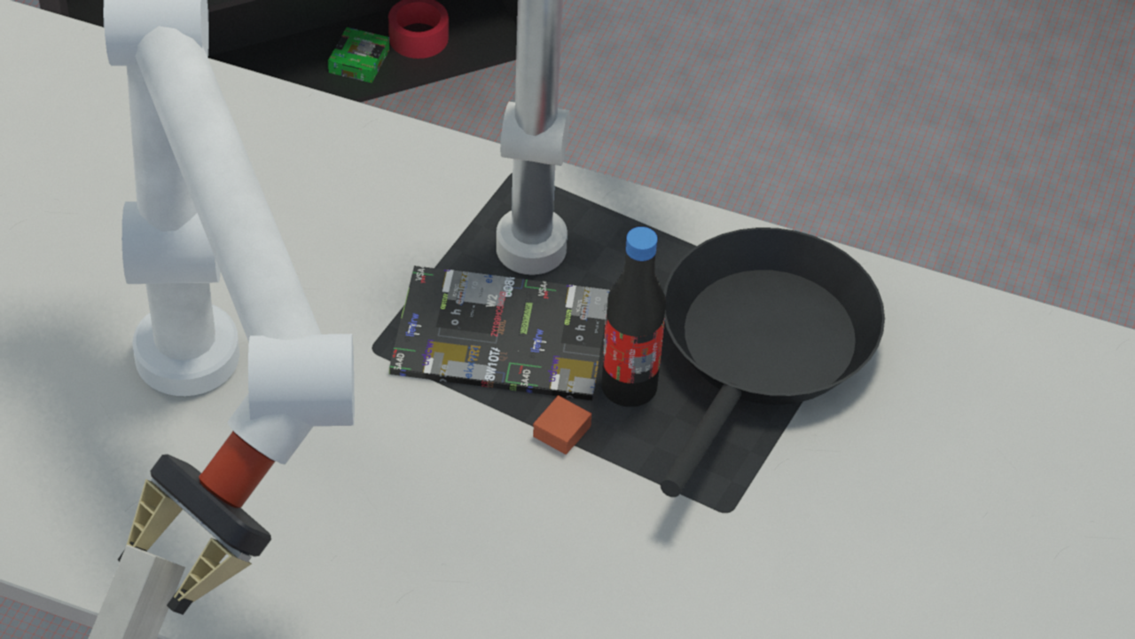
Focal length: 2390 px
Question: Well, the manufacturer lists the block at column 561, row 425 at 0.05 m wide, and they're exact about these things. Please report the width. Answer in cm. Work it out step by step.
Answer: True size: about 5.0 cm, as given
There's nothing to calculate: the width is 5.0 cm.
